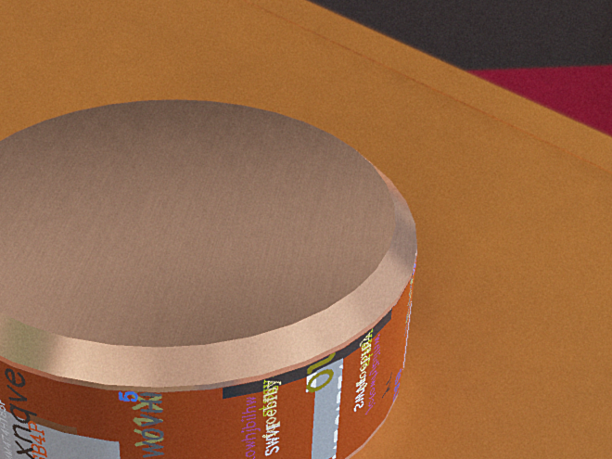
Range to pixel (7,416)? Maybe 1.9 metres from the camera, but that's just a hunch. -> 0.173 metres
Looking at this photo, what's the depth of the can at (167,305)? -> 0.172 metres
